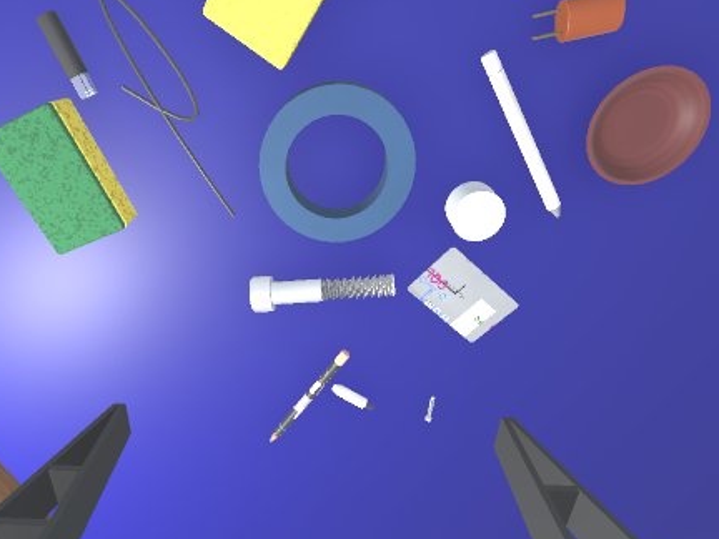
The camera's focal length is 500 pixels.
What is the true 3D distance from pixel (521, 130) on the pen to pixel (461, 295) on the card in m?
Around 0.142 m
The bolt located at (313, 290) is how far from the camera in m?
Around 0.417 m
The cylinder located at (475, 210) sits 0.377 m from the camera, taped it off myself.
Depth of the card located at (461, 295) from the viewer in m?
Around 0.435 m
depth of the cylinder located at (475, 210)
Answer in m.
0.377 m
